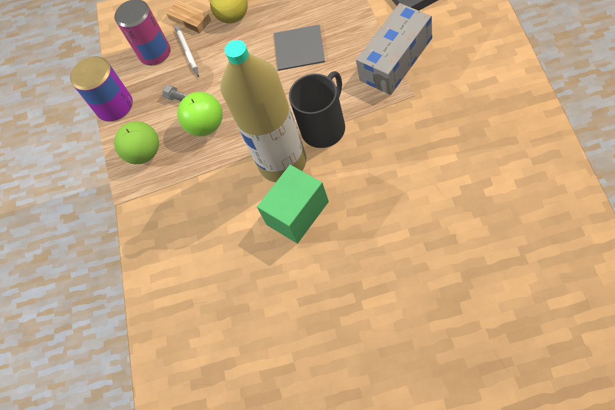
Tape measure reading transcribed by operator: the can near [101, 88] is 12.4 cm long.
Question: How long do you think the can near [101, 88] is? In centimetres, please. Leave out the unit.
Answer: 12.4

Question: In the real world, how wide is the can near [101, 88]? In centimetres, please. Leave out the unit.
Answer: 7.2

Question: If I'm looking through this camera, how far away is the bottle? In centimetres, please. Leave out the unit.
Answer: 102.1

